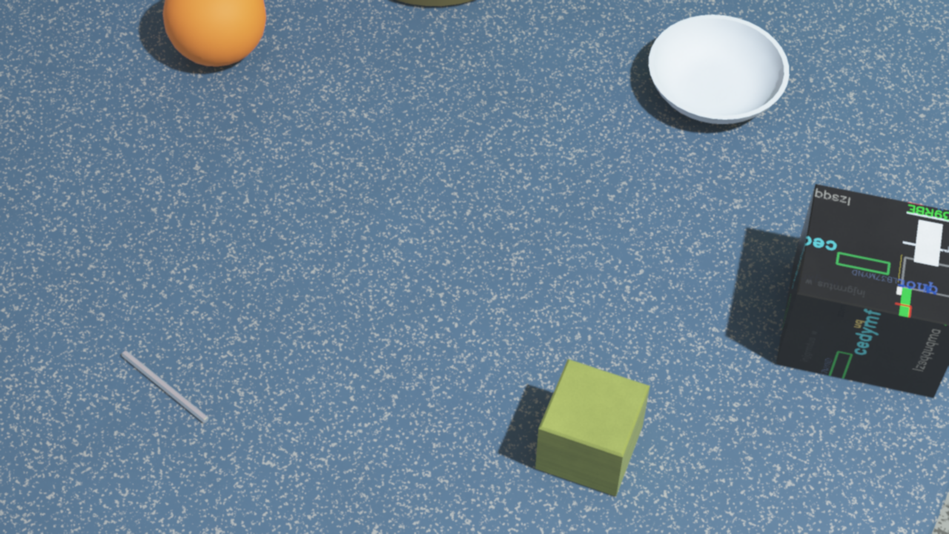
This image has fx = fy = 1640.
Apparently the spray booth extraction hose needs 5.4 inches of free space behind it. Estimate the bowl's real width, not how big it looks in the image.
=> 3.4 inches
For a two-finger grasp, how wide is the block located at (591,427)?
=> 2 inches
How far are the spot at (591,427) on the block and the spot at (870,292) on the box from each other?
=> 6.6 inches
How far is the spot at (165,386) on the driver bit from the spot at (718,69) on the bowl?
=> 16.1 inches
